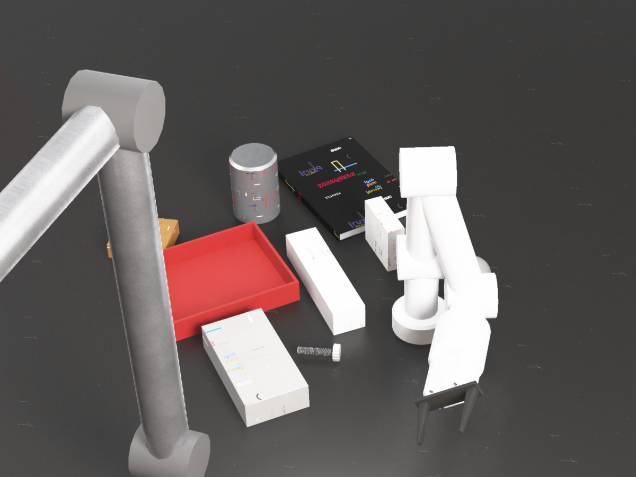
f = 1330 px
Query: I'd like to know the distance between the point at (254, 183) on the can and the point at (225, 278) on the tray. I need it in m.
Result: 0.16 metres
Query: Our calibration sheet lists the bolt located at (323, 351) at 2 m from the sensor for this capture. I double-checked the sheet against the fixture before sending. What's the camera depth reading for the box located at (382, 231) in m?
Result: 2.14 metres
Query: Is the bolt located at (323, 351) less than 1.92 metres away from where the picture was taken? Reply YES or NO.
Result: NO
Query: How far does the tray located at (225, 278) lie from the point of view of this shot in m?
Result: 2.16 metres
